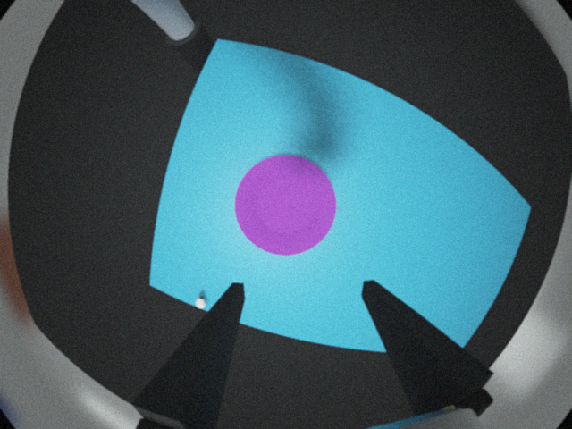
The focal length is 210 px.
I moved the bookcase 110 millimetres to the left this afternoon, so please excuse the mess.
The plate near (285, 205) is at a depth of 404 millimetres.
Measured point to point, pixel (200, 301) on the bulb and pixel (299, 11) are 1793 millimetres apart.
